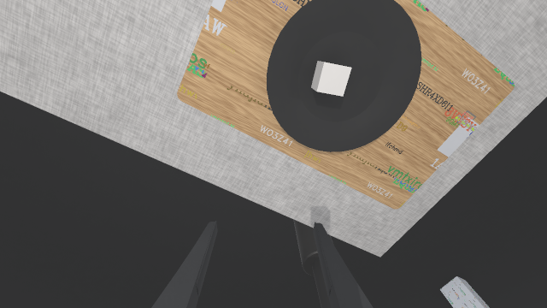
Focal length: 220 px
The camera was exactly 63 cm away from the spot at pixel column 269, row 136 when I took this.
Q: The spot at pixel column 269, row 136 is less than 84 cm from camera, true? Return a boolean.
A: True
